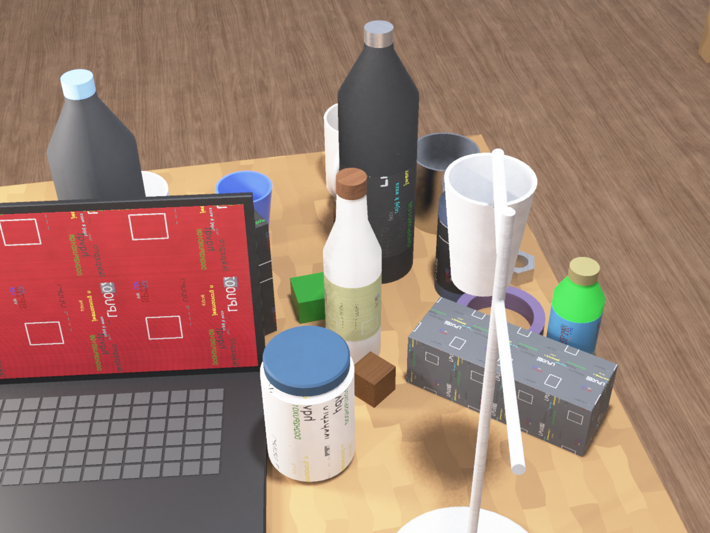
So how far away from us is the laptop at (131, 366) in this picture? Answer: 1040 millimeters, roughly.
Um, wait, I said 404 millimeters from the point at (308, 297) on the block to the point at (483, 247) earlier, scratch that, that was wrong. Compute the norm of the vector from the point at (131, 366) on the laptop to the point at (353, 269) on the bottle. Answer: roughly 260 millimeters
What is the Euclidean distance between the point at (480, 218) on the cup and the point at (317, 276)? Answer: Straight line: 425 millimeters.
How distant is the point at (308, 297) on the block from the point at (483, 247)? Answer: The distance is about 386 millimeters.
